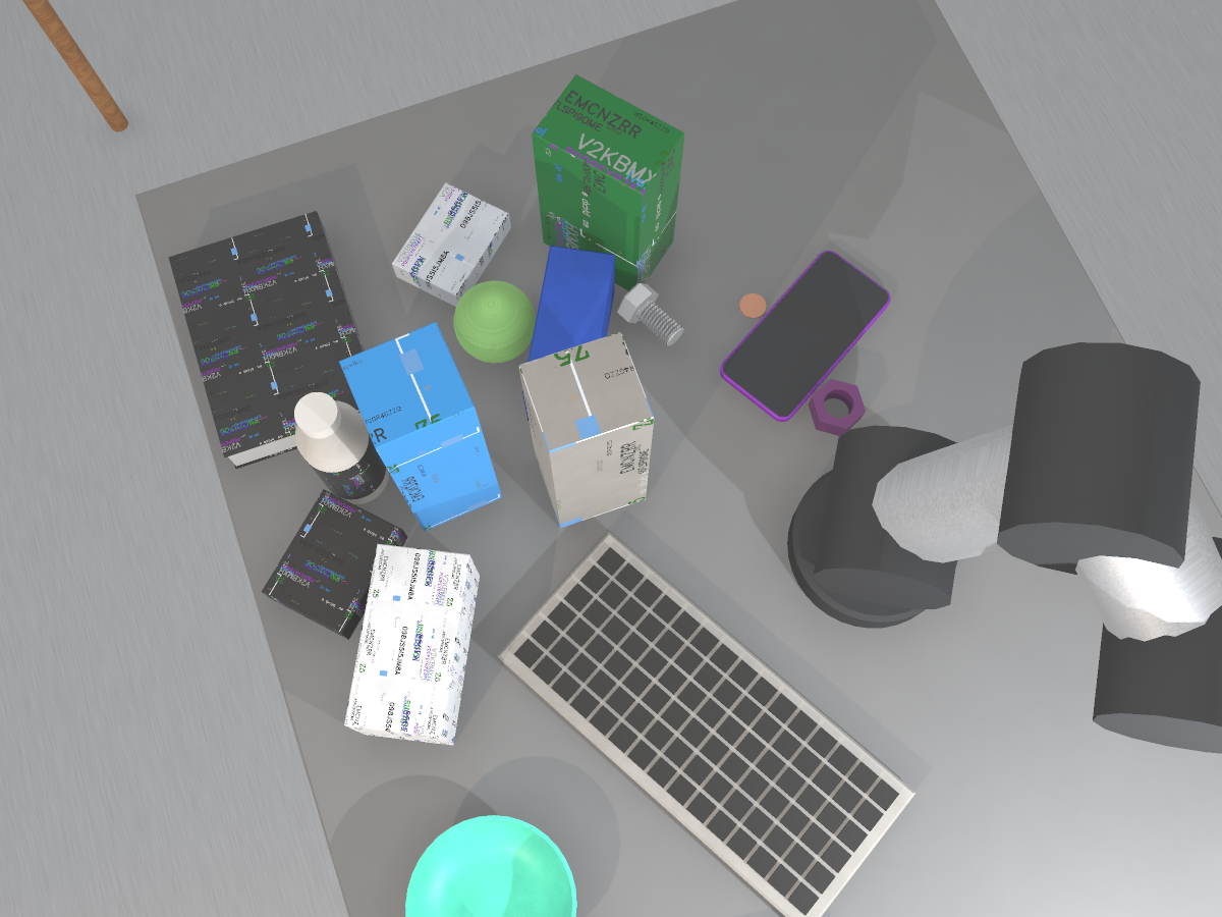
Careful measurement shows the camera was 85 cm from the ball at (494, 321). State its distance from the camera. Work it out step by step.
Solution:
Depth ≈ 85.0 cm (your figure)
Answer: 85.0 cm
